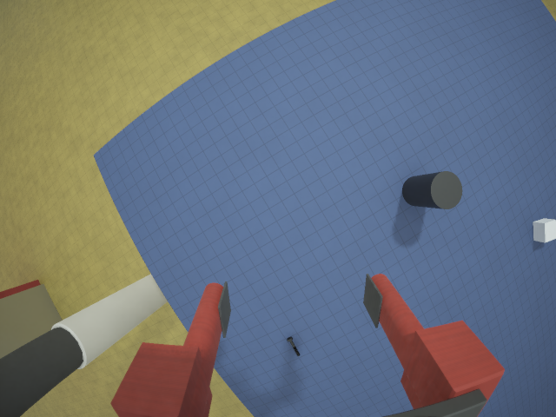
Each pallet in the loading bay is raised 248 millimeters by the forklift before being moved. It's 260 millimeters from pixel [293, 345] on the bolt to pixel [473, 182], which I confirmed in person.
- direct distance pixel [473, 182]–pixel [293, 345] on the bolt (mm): 260
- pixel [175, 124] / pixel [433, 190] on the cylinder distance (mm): 255
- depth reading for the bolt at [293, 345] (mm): 279
